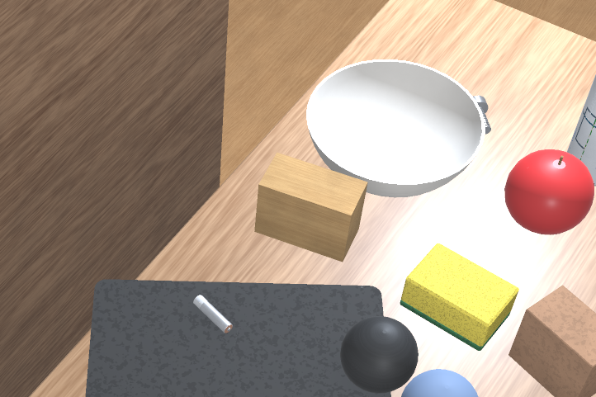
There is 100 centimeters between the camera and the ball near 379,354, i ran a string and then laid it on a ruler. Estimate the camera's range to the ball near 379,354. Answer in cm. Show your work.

Distance from the camera ~ 100.0 cm (as stated)
Answer: 100.0 cm
